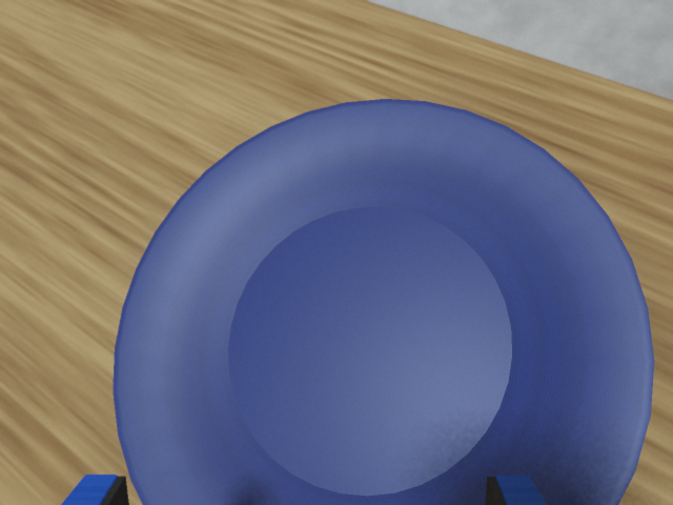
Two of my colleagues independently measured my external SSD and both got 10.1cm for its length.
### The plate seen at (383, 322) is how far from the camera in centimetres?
23.3

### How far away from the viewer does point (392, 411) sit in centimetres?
22

